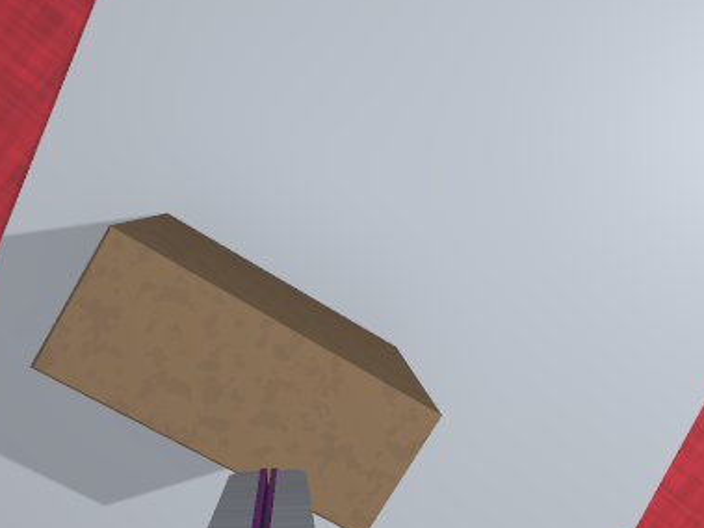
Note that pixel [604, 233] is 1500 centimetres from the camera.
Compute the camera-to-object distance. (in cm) It looks closer to 22.7 centimetres, so I'd double-check that 1500 centimetres.
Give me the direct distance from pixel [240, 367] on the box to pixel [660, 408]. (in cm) 16.3 centimetres.
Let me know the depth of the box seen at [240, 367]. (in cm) 14.9 centimetres.
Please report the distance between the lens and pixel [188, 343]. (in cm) 14.7 centimetres.
